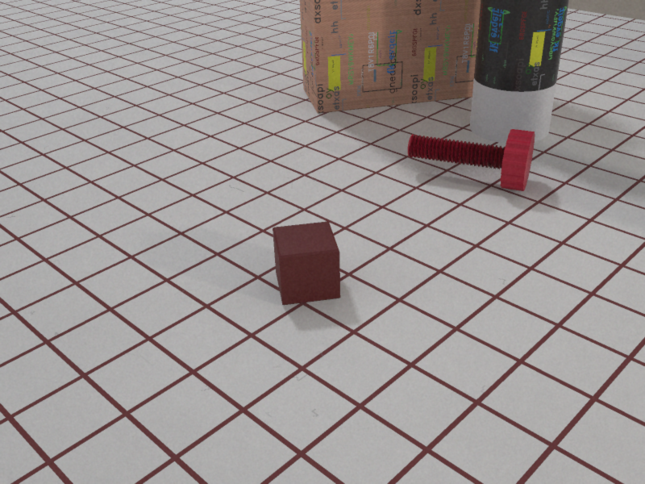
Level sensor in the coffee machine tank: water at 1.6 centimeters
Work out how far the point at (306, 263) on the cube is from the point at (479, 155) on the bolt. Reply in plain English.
Just about 16.8 centimeters.
